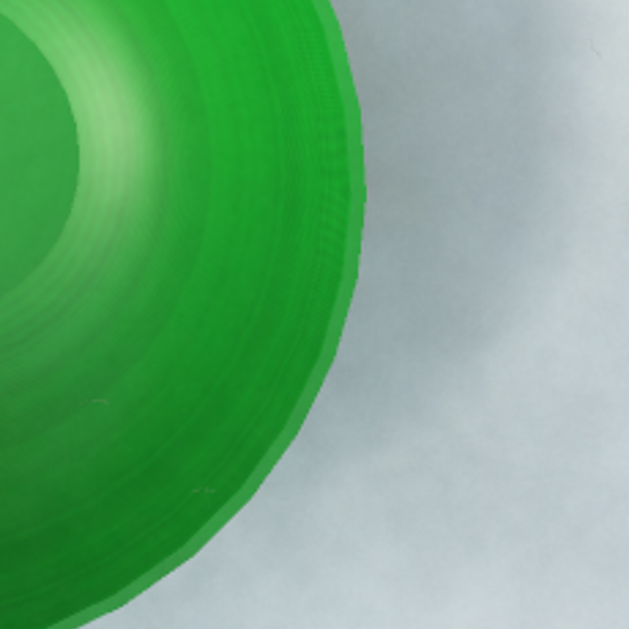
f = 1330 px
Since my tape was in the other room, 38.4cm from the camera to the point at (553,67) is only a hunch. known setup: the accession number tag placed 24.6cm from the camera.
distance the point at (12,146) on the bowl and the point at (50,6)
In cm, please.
3.3 centimetres
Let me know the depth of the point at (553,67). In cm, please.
32 centimetres
